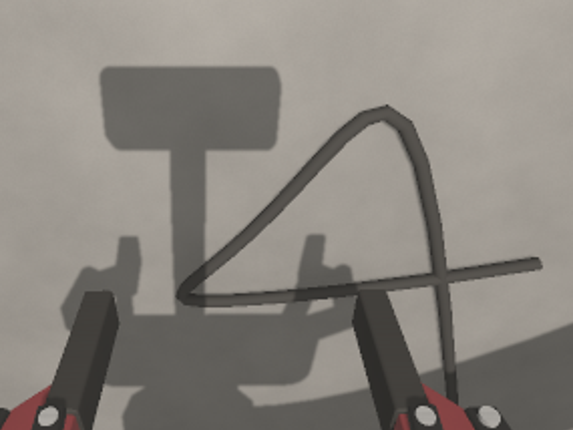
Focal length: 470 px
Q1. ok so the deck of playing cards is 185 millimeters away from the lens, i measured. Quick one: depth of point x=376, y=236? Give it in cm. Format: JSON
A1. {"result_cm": 23.2}

